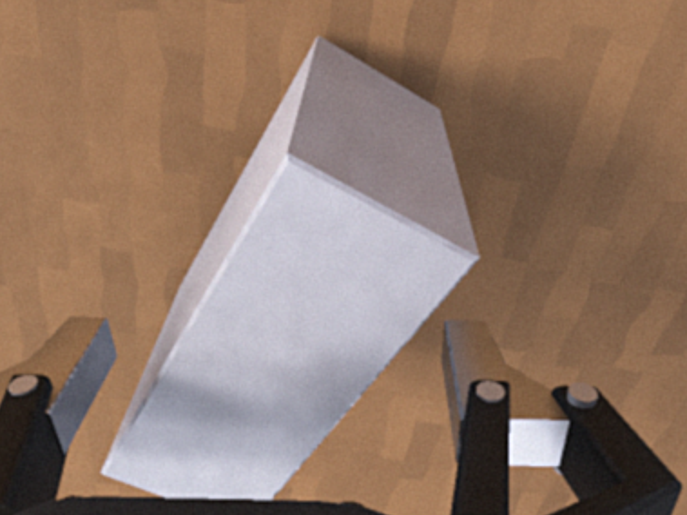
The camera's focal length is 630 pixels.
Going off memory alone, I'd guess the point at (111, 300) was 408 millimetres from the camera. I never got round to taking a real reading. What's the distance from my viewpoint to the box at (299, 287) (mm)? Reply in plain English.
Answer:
104 mm from the camera.
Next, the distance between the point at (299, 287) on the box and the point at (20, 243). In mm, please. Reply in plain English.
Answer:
They're about 120 mm apart.
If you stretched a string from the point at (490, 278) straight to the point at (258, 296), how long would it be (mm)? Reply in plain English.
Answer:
Around 100 mm, point to point.
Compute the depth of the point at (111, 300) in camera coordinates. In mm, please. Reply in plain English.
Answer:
The point at (111, 300) sits about 196 mm away.
